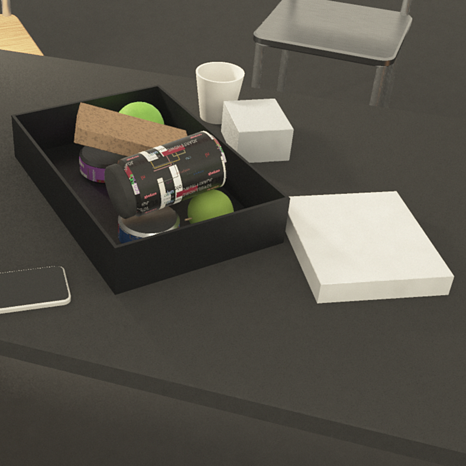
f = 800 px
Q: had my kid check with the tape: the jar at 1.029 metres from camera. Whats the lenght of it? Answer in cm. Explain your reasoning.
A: Depth ≈ 102.9 cm (your figure)
Edge pixels: (108, 195), (224, 155)
Size in pixels = √((224 − 108)² + (195 − 155)²) = 123 px
Real size = depth × size in pixels ÷ focal length = 102.9 × 123 ÷ 800 = 15.8 cm
